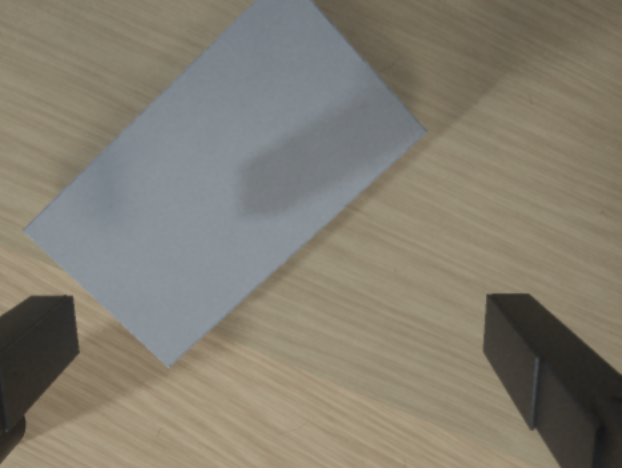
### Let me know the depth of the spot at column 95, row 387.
210 millimetres

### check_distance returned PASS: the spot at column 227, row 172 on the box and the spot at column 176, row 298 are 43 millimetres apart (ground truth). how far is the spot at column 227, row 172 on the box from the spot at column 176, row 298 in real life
43 millimetres

